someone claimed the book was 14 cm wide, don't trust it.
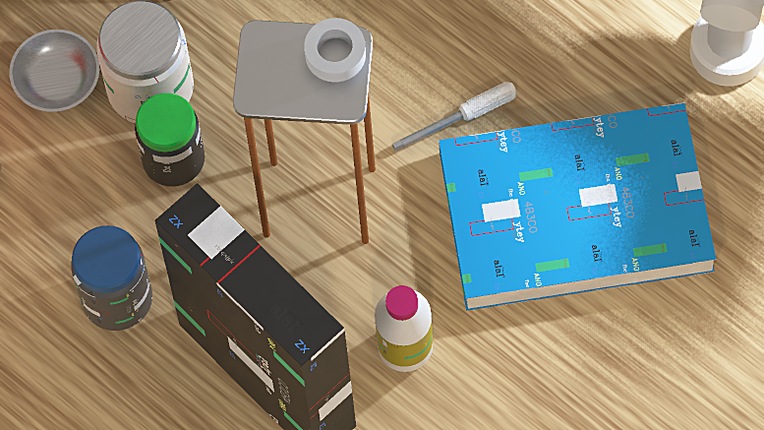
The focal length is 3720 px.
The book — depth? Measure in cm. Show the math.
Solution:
True size ≈ 17.0 cm
Endpoints: (564, 121), (590, 290)
Size in pixels = √((590 - 564)² + (290 - 121)²) = 171 px
Distance = focal length · true size / size in pixels = 3720 · 17.0 / 171 = 369.8 cm
